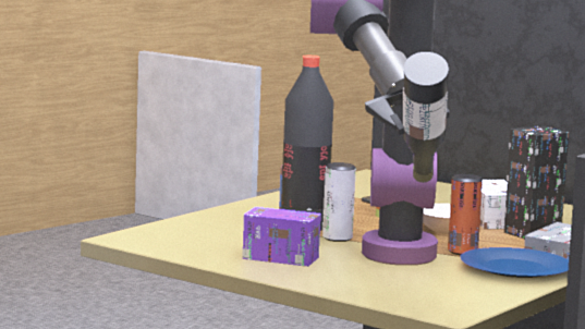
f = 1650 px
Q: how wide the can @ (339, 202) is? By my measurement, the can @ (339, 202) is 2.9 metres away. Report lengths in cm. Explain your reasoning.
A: Depth ≈ 290.0 cm (as stated)
Endpoints: (325, 201), (353, 202)
Size in pixels = sqrt((353 - 325)^2 + (202 - 201)^2) = 28 px
Real size = depth * size in pixels / focal length = 290.0 * 28 / 1650 = 4.9 cm
